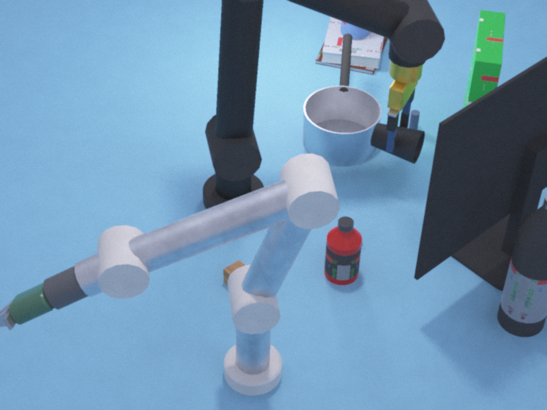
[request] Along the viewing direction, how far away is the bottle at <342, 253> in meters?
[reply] 1.97m
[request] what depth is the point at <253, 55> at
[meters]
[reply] 1.91m
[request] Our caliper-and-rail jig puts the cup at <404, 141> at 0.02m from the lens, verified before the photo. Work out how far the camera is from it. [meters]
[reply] That 0.02m doesn't fit this picture. I'd estimate 2.13m.
